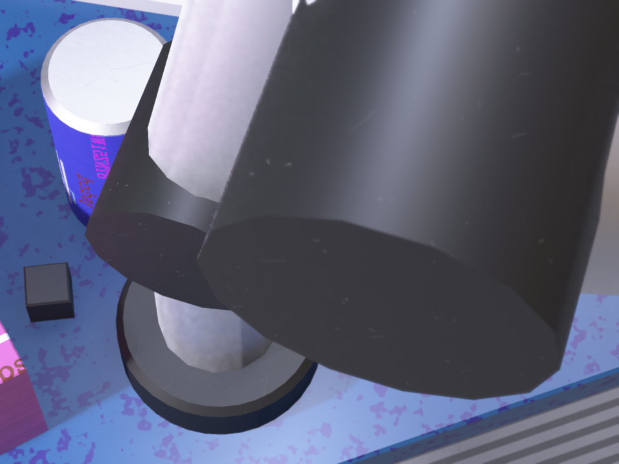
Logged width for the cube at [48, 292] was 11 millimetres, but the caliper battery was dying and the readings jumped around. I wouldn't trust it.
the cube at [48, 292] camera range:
810 millimetres
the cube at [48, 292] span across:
24 millimetres
